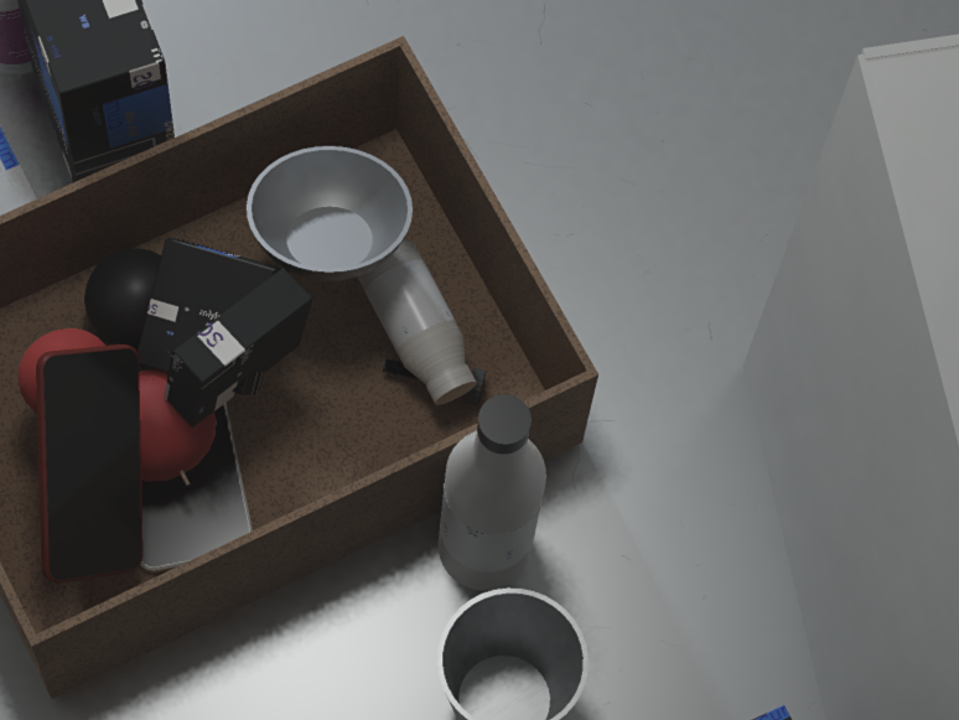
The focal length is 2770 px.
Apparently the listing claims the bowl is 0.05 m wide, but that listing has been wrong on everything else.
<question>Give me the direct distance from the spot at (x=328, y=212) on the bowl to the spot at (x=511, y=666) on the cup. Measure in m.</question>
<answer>0.31</answer>
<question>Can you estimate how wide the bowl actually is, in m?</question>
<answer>0.1</answer>
